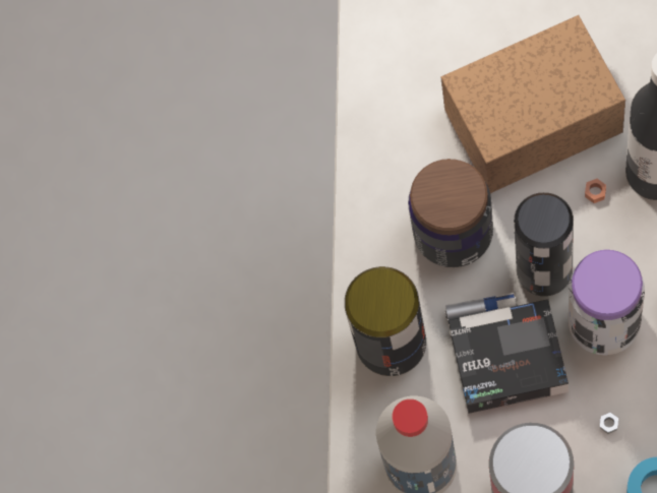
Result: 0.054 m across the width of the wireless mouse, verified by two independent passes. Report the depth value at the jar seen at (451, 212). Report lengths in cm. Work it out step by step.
True size ≈ 7.3 cm
Opposite edges: (410, 216), (491, 209)
Size in the image = √((491 - 410)² + (216 - 209)²) = 81 px
Focal length ≈ 2130 px
Distance from the camera = focal length × true size / size in the image = 2130 × 7.3 / 81 = 192.0 cm
